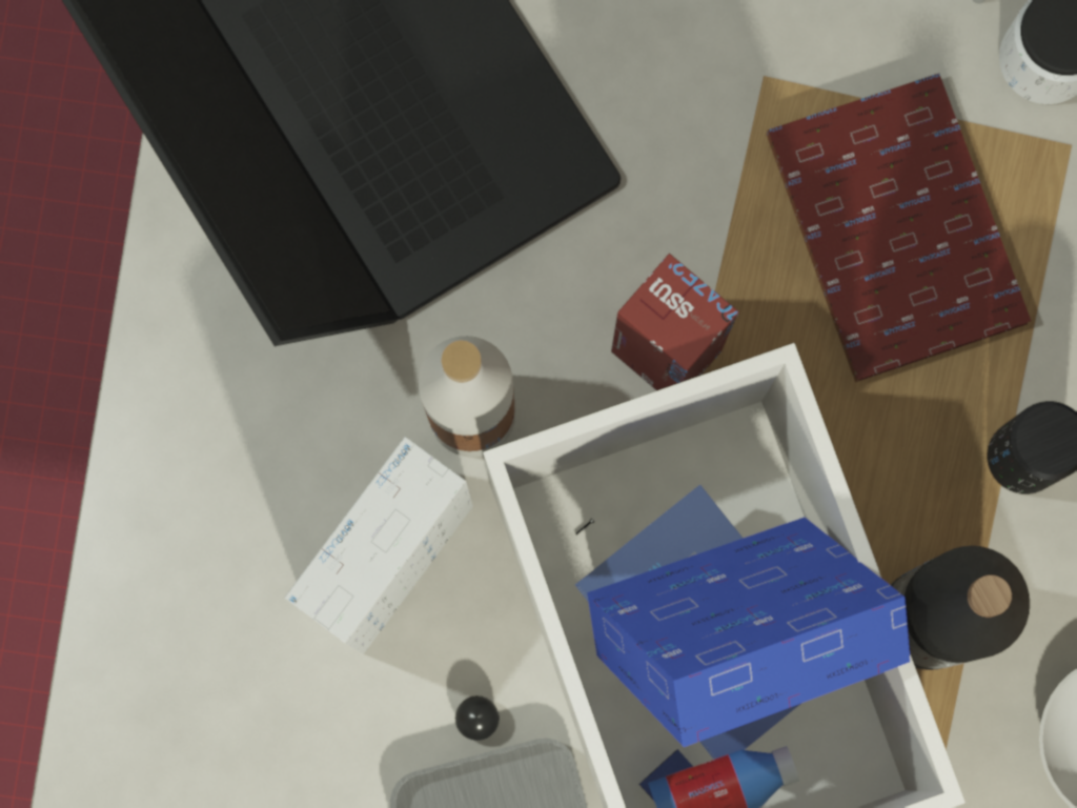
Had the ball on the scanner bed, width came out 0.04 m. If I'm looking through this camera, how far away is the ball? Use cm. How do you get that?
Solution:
Actual size = 4.0 cm (from the question)
Opposite edges: (454, 718), (499, 718)
Size in the image = 499 - 454 = 45 px
Focal length ≈ 2540 px
Depth = focal length * actual size / size in the image = 2540 * 4.0 / 45 = 225.8 cm
